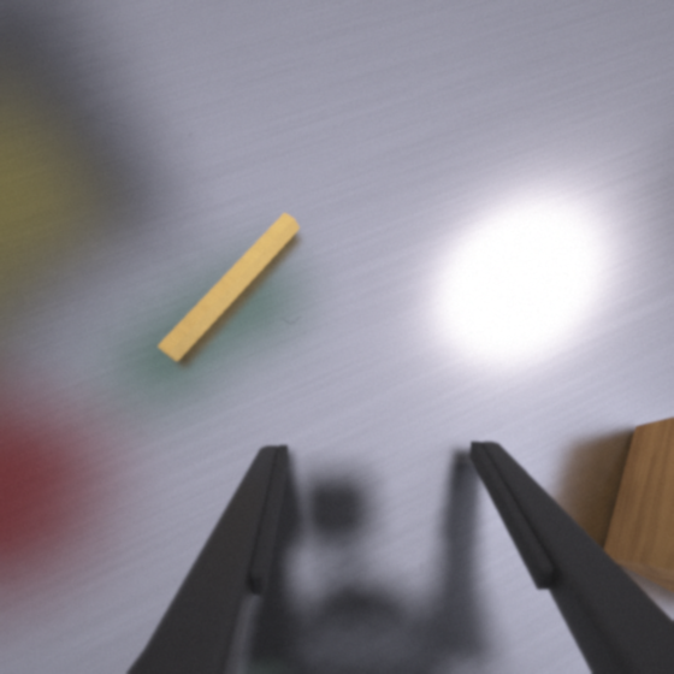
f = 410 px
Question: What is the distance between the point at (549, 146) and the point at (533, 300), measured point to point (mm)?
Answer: 67 millimeters

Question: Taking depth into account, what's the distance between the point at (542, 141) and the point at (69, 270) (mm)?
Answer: 173 millimeters

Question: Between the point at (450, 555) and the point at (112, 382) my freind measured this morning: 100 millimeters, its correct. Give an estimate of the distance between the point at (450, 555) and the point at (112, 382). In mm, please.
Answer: 100 millimeters

